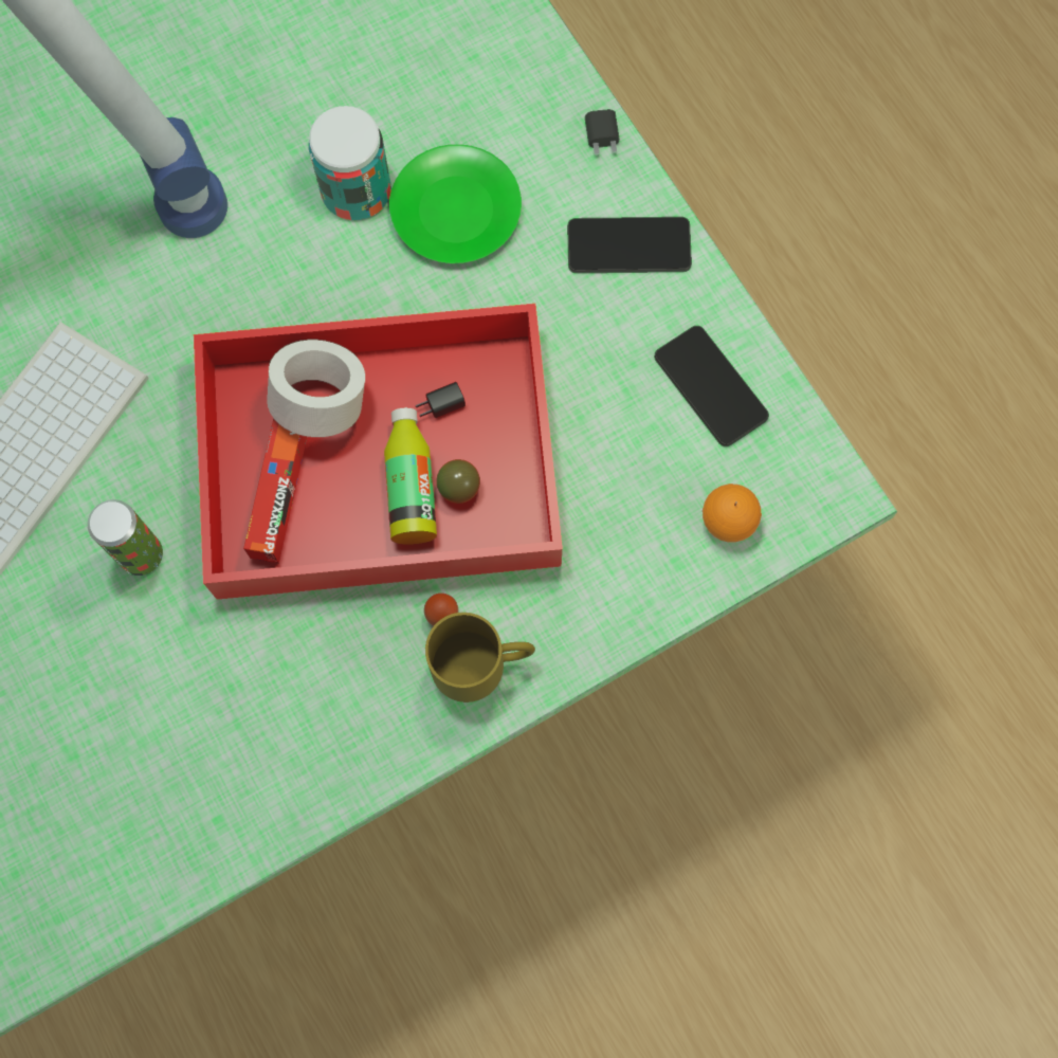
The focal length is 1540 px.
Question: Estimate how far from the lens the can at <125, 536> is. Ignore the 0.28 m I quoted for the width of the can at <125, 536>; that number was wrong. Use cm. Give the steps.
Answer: Physical span ~ 5.1 cm
Edge pixels: (108, 554), (142, 520)
Span in the image = sqrt((142 - 108)**2 + (554 - 520)**2) = 48 px
Distance from the camera = focal length * physical span / span in the image = 1540 * 5.1 / 48 = 163.6 cm
